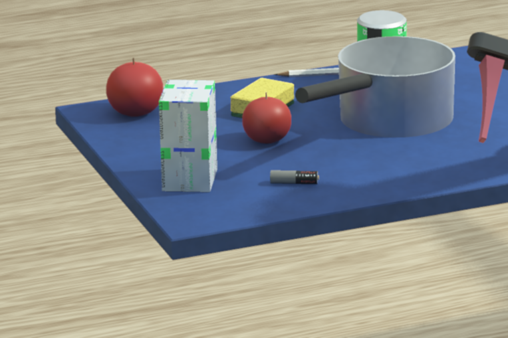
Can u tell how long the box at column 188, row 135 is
0.15 m
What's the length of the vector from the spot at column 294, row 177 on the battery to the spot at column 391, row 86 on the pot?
0.23 m
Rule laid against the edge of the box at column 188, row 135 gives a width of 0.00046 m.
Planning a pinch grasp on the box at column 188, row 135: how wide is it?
That 0.00046 m doesn't fit this picture. I'd estimate 0.08 m.
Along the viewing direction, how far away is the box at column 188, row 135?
3.86 m
